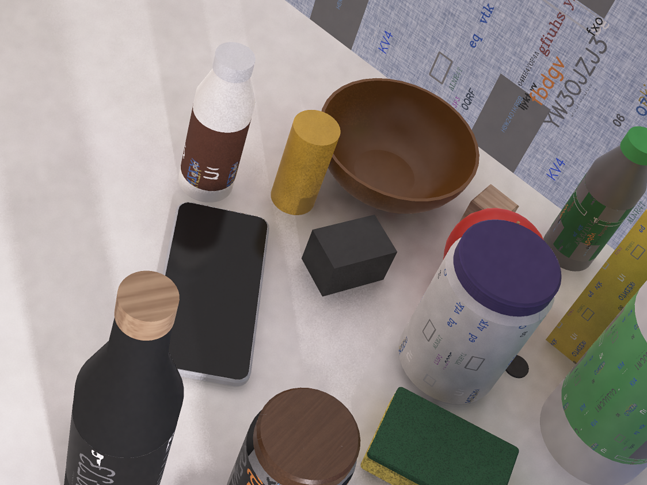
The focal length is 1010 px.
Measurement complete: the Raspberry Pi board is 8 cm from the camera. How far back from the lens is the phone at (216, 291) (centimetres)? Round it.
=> 78
